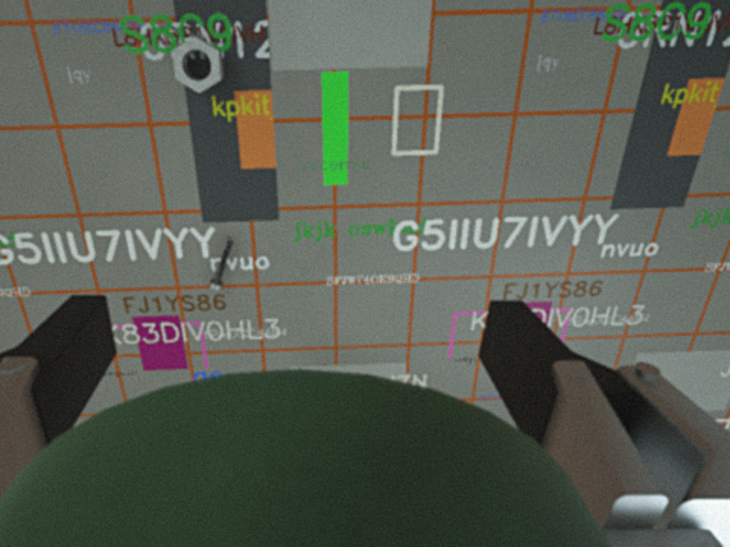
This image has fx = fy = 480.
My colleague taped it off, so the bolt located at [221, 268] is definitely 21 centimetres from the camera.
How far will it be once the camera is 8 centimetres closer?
13 centimetres.

